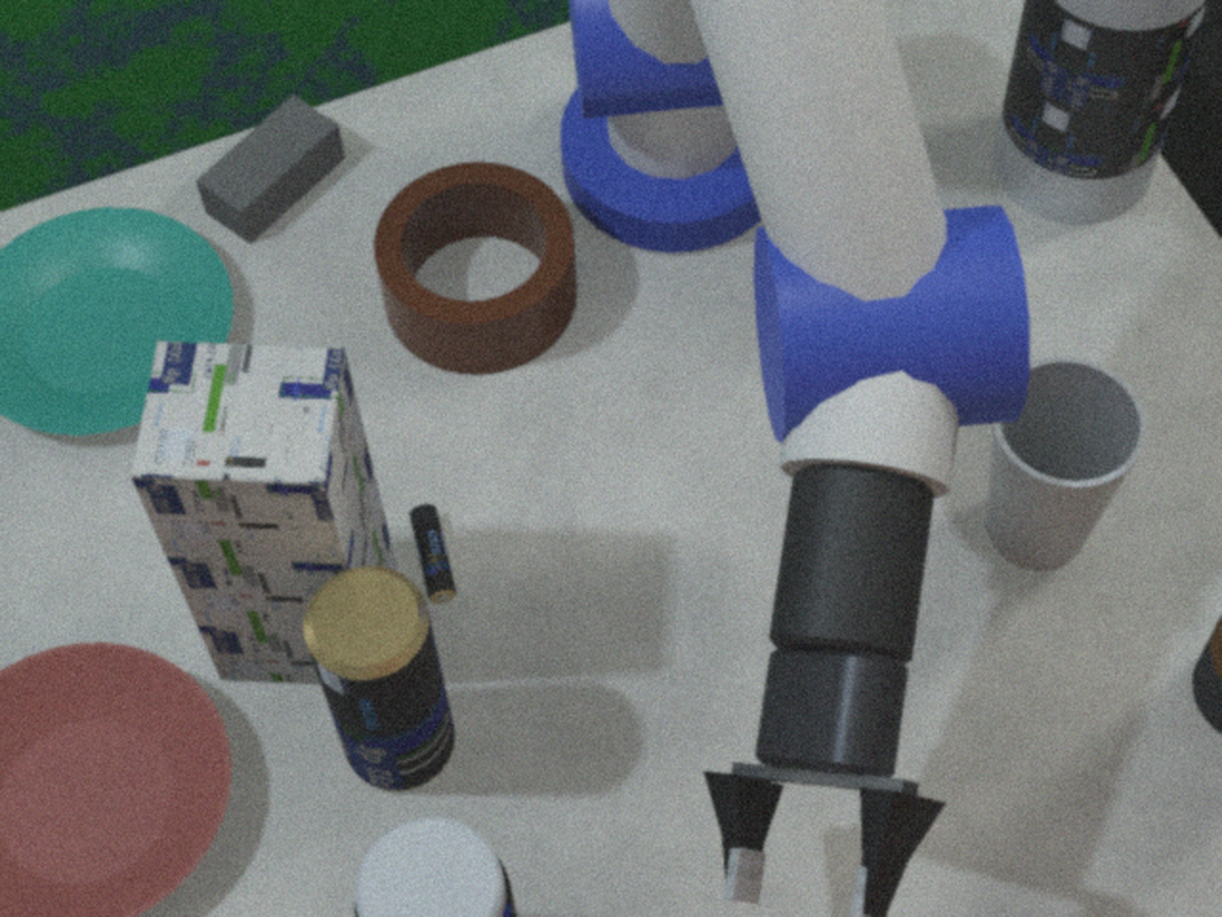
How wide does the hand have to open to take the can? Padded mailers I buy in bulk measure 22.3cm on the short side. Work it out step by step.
Distance ≈ 89.2 cm
Endpoints: (324, 693), (439, 664)
Span in pixels = √((439 − 324)² + (693 − 664)²) = 119 px
Focal length ≈ 2080 px
Real span = distance × span in pixels ÷ focal length = 89.2 × 119 ÷ 2080 = 5.1 cm
